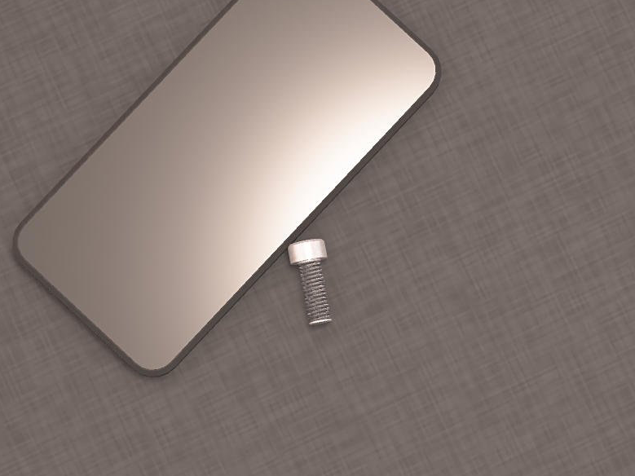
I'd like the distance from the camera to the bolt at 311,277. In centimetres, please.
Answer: 118.9
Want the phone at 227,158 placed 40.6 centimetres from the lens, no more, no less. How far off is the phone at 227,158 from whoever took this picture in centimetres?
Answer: 119.4
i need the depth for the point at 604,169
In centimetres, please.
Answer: 120.3
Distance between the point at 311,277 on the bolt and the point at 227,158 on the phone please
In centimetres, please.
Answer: 4.9
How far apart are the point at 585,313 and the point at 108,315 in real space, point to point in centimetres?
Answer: 15.8
